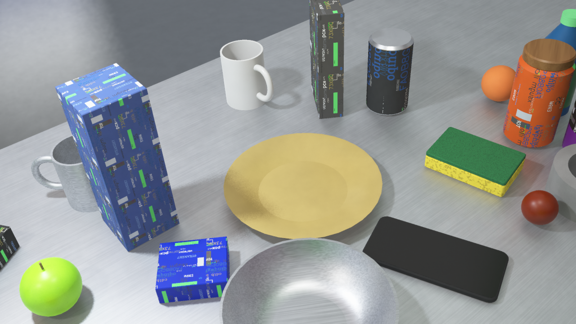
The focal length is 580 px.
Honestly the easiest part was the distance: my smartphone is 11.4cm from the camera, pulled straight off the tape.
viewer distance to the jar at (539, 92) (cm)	77.5
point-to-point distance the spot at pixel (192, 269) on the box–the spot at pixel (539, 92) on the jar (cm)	50.5
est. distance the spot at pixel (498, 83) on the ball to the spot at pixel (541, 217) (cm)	27.2
